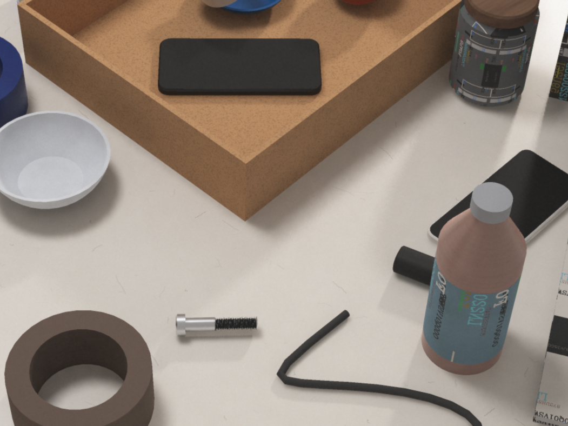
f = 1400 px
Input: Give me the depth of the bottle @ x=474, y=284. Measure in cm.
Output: 106
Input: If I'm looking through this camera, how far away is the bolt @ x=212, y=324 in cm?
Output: 115
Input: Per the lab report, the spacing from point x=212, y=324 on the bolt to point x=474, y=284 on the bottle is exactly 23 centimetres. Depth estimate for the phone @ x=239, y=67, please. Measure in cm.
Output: 138
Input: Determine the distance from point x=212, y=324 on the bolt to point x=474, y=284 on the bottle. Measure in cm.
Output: 23
